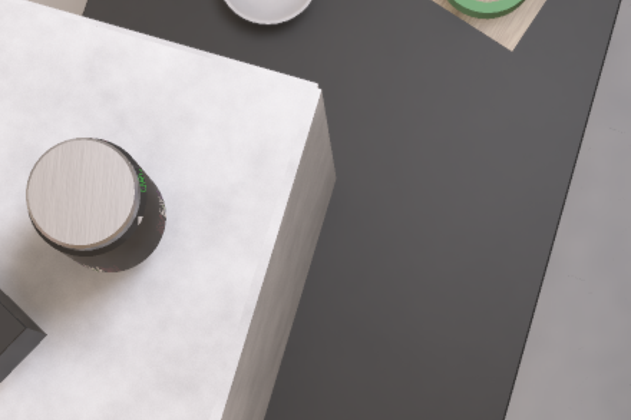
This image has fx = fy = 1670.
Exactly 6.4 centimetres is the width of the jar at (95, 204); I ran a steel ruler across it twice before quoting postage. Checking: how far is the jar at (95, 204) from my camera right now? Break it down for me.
Physical size = 6.4 cm (your figure)
Opposite edges: (54, 246), (137, 163)
Apparent size = sqrt((137 - 54)^2 + (246 - 163)^2) = 117 px
Distance from the camera = focal length * physical size / apparent size = 1670 * 6.4 / 117 = 91.4 cm
